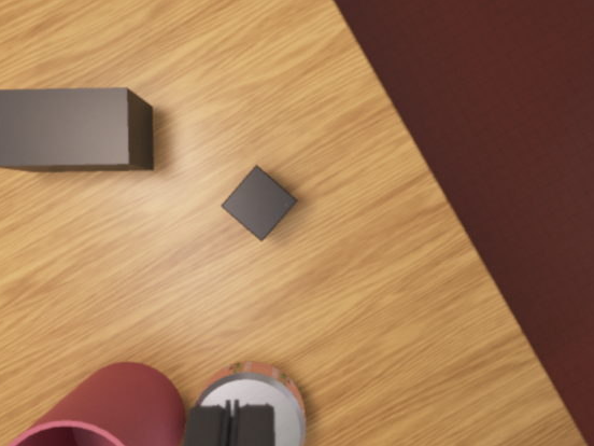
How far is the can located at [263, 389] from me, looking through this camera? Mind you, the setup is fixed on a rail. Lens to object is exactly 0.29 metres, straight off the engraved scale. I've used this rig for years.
0.29 metres
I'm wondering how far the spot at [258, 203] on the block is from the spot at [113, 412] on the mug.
0.13 metres
